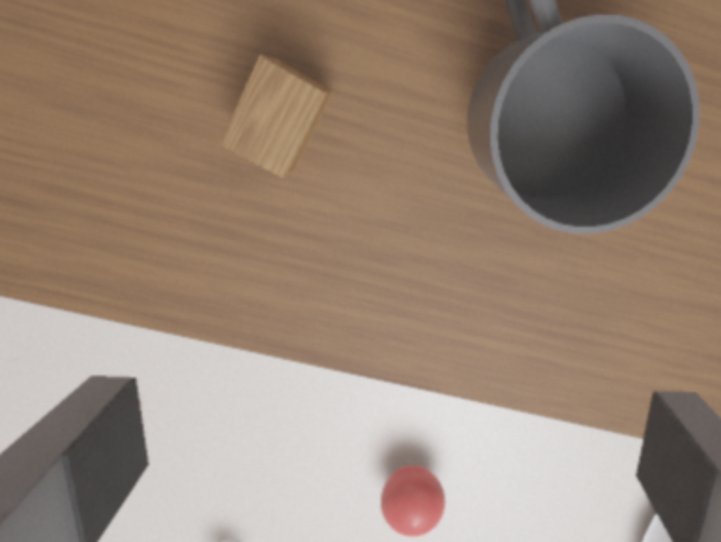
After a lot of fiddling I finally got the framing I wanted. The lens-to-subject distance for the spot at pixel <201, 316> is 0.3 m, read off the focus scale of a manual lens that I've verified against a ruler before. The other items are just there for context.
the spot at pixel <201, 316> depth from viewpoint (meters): 0.3
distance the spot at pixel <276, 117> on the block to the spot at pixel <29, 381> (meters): 0.203
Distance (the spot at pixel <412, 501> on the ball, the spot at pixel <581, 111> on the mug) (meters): 0.214
